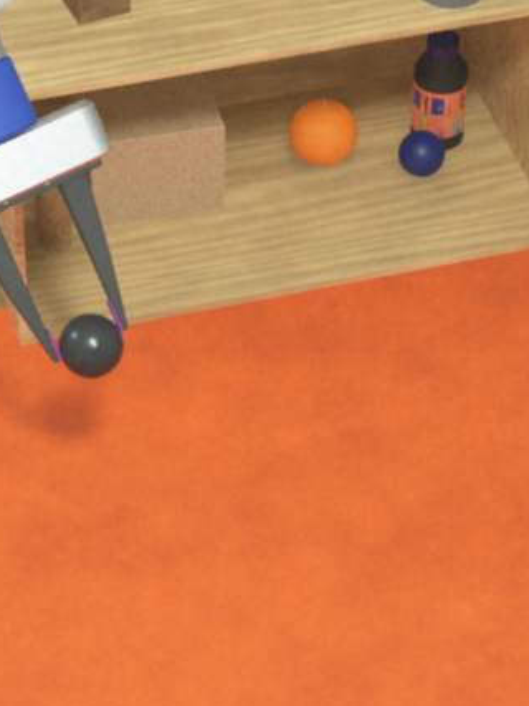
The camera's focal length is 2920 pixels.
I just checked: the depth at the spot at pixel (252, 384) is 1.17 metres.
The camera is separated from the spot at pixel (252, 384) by 1.17 metres.
